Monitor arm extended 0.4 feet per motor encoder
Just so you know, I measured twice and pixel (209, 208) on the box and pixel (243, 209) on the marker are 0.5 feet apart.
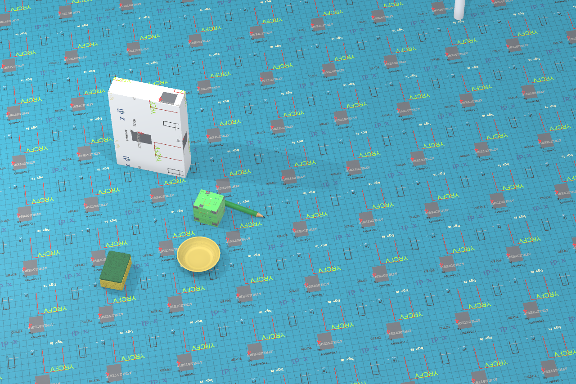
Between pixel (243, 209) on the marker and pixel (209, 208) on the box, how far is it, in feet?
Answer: 0.5
